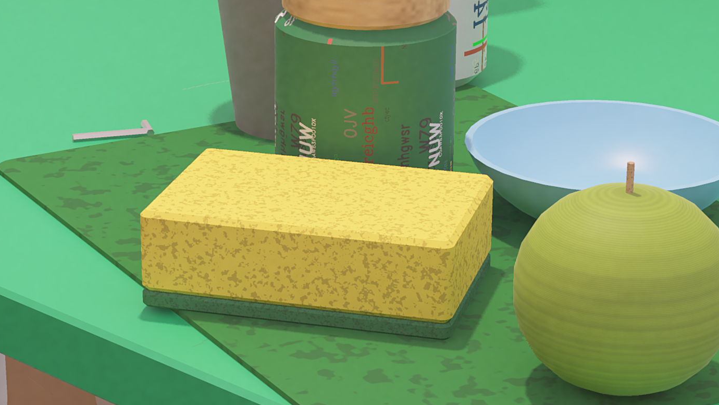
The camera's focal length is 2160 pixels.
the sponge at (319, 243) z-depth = 750 mm
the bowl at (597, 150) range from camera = 906 mm
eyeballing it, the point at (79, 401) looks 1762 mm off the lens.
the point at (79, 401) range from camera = 1912 mm
